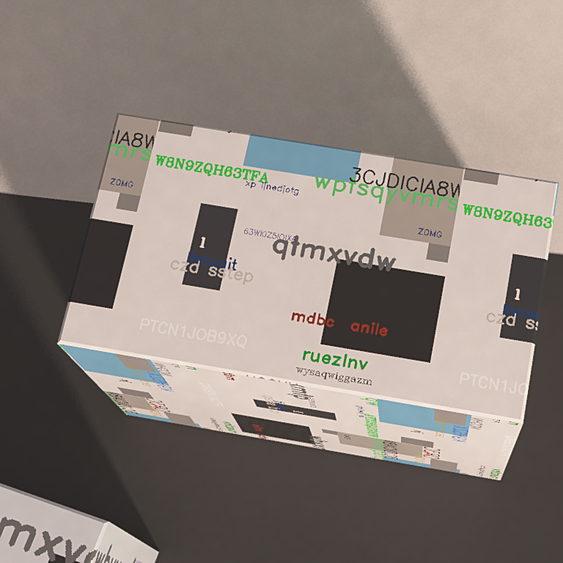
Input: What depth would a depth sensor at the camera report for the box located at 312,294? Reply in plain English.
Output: It's roughly 34.4cm from the lens.
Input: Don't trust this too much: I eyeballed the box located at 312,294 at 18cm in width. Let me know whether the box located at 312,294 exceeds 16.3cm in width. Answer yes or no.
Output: No
